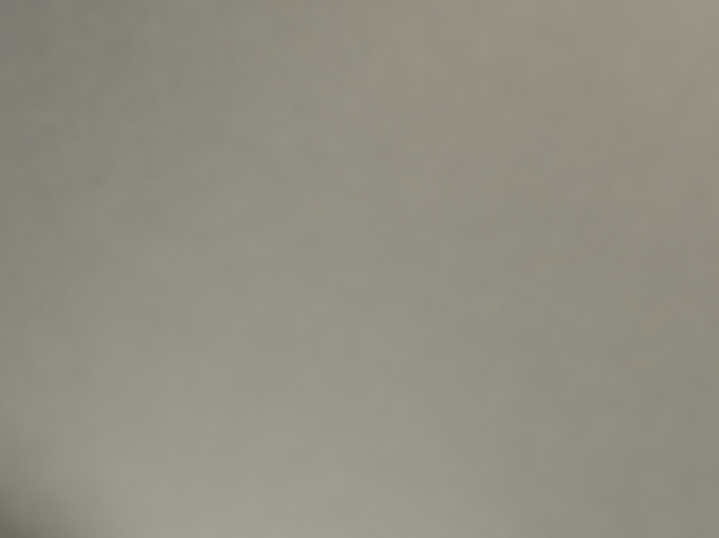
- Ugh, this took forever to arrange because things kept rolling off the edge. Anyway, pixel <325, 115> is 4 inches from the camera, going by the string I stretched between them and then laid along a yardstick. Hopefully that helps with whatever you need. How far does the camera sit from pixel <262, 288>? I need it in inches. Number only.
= 4
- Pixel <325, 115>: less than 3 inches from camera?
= no
